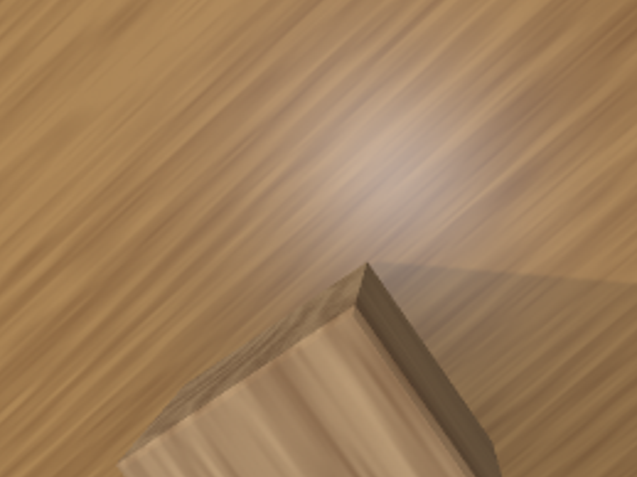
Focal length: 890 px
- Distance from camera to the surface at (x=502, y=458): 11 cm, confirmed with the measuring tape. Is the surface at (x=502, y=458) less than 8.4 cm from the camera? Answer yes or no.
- No
